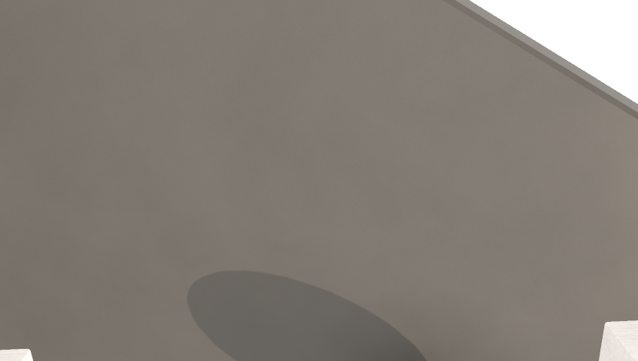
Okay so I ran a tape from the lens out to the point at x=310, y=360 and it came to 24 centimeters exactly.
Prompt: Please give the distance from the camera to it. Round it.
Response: 24 centimeters

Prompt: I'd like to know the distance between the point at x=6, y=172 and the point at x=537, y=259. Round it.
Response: 19 centimeters

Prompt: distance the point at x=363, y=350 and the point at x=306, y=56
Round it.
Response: 12 centimeters

